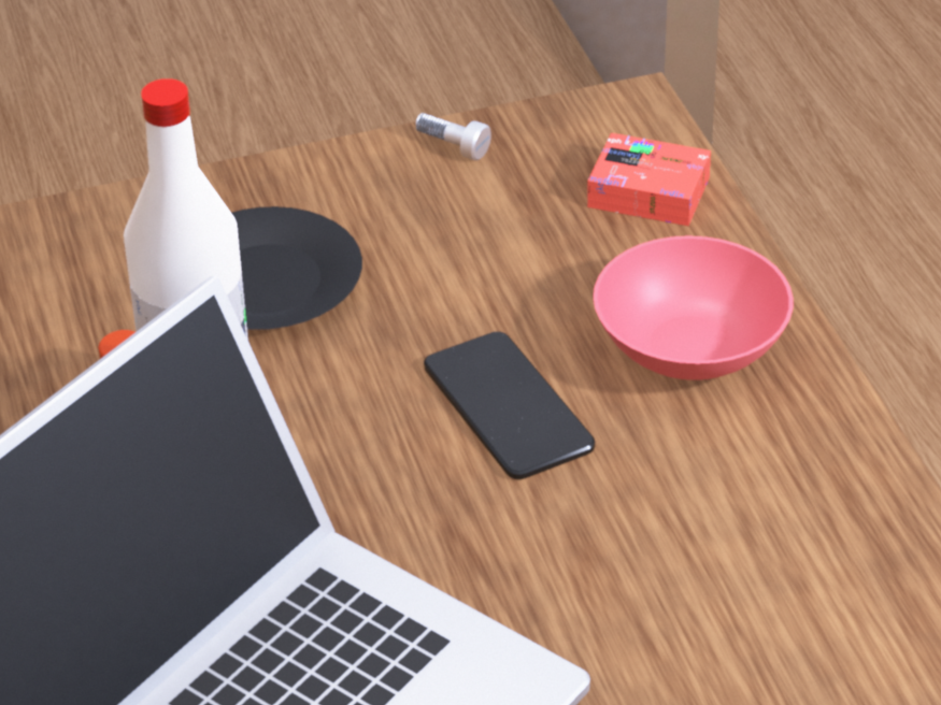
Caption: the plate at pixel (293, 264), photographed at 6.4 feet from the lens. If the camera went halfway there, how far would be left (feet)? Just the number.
3.2
